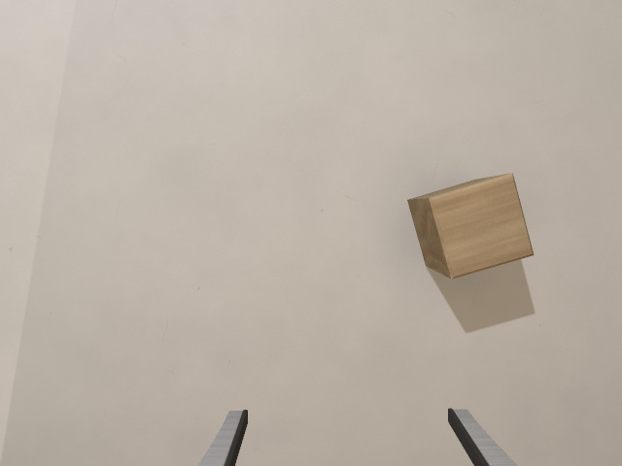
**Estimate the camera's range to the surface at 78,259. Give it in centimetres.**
18.8 centimeters

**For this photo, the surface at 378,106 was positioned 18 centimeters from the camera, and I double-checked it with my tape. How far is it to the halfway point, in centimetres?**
9 centimeters

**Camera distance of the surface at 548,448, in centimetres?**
19.3 centimeters

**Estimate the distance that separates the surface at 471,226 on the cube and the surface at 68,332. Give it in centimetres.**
21.7 centimeters

